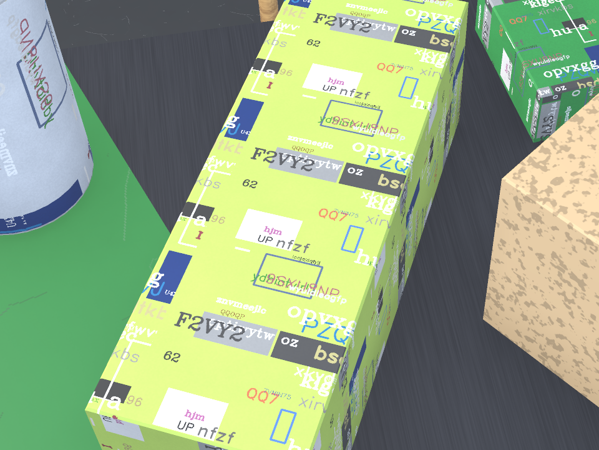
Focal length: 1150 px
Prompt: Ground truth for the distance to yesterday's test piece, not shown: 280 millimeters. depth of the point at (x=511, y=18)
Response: 503 millimeters

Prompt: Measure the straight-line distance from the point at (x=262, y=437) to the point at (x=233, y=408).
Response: 14 millimeters

